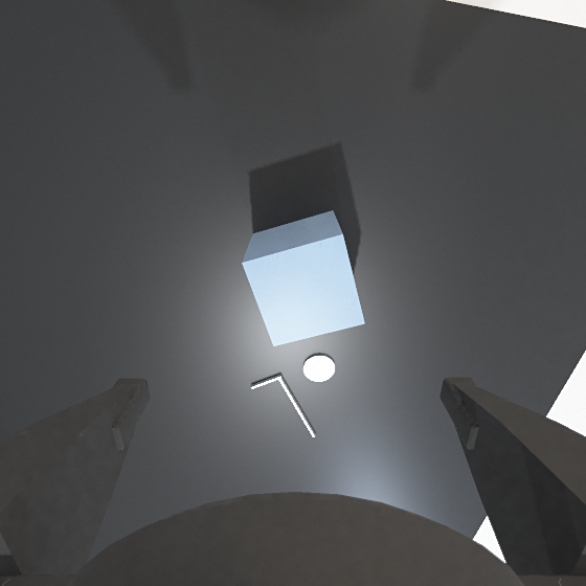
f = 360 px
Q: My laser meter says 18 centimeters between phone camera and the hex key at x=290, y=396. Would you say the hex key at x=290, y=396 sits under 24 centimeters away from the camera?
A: yes
